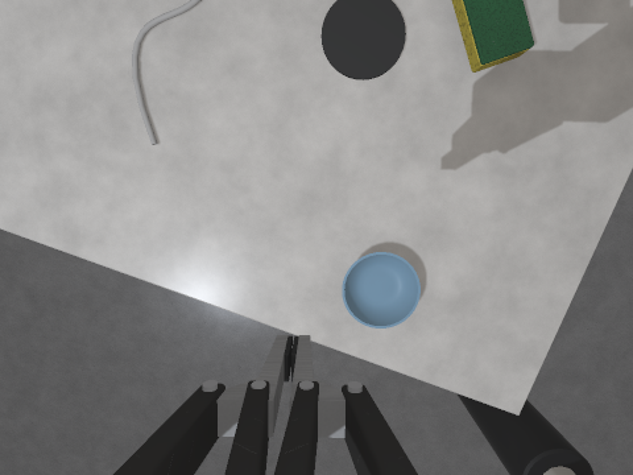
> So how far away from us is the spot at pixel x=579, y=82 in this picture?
39.8 cm
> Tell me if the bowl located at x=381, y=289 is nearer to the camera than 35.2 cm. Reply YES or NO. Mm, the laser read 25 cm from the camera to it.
YES
